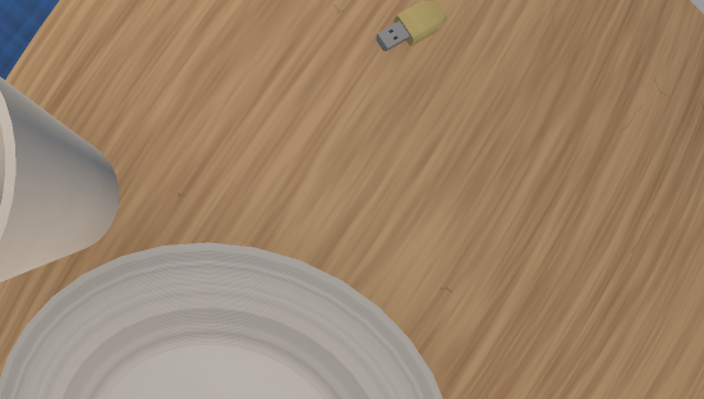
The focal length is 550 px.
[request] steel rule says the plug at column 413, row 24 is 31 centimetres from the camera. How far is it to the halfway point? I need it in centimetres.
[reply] 15.5 centimetres
